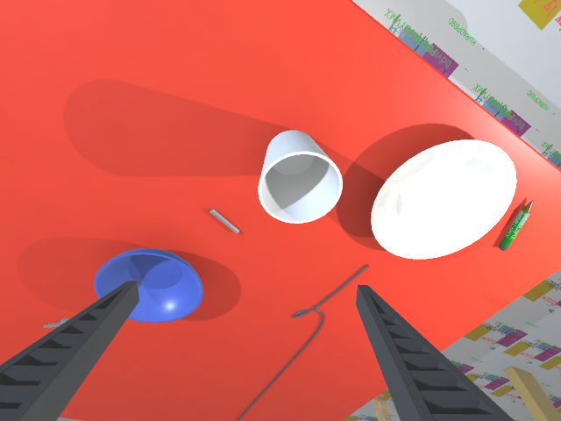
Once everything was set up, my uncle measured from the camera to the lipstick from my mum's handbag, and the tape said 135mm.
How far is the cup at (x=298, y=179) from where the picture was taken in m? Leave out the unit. 0.391
